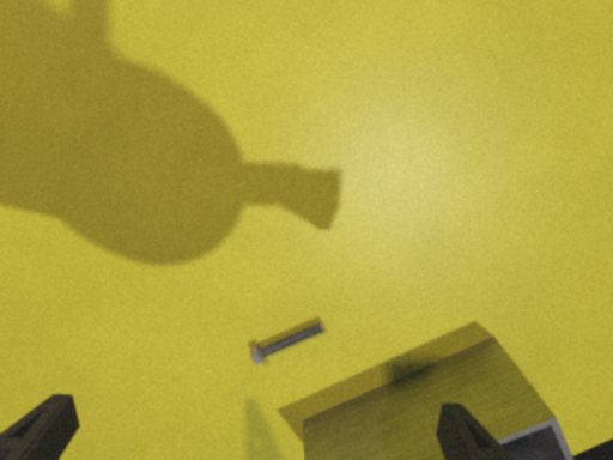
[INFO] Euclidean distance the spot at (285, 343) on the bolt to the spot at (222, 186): 9.2 cm
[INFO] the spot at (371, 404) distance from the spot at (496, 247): 11.4 cm
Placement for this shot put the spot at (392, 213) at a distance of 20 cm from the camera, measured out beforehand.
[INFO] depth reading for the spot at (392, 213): 20 cm
